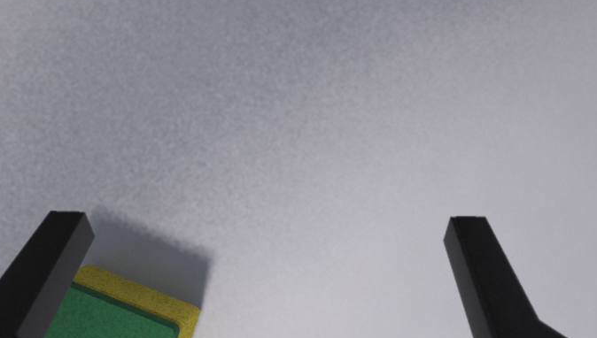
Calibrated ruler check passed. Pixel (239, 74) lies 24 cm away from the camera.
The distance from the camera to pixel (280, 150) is 23.7 cm.
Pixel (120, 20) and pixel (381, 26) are 14.1 cm apart.
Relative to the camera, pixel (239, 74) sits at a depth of 24 cm.
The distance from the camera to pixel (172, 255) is 24.6 cm.
